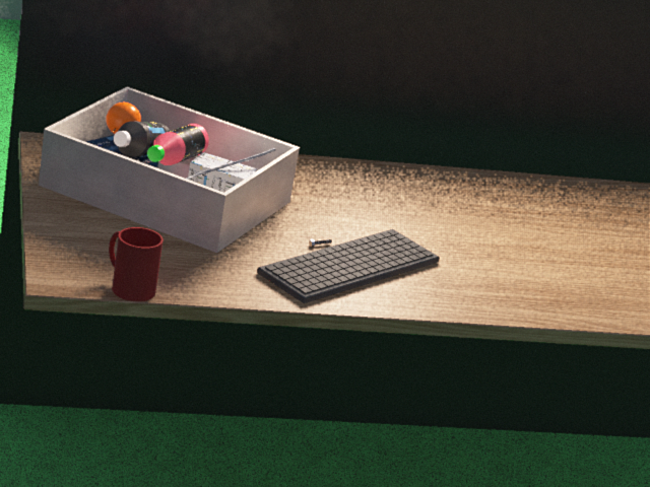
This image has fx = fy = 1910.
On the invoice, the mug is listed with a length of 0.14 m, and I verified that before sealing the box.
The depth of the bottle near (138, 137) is 4 m.
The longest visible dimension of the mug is 0.14 m.
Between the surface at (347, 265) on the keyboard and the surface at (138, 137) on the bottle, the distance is 0.53 m.
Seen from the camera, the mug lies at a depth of 3.6 m.
